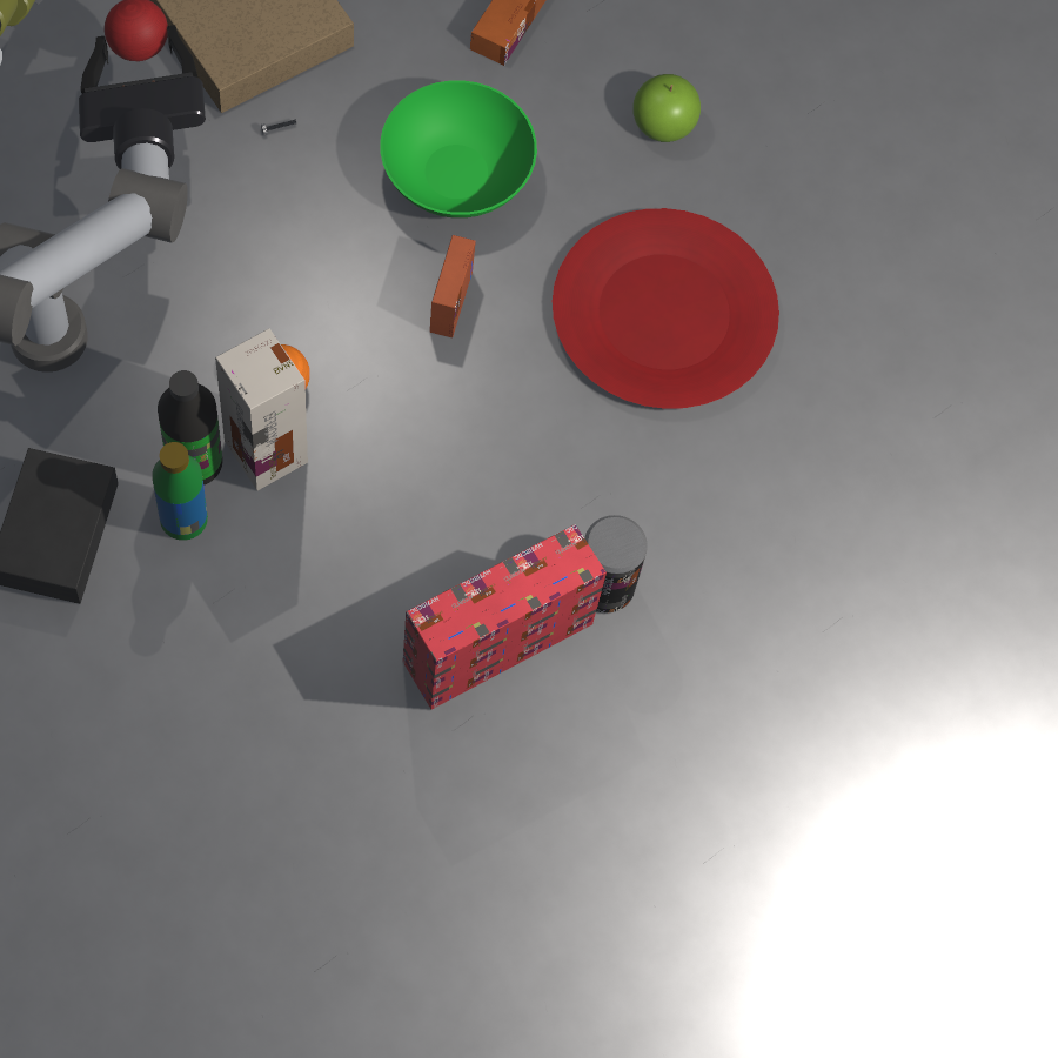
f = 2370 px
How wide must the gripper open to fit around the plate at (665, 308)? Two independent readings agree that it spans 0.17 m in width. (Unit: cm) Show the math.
Actual size ≈ 17.0 cm, as given
There's nothing to calculate: the width is 17.0 cm.
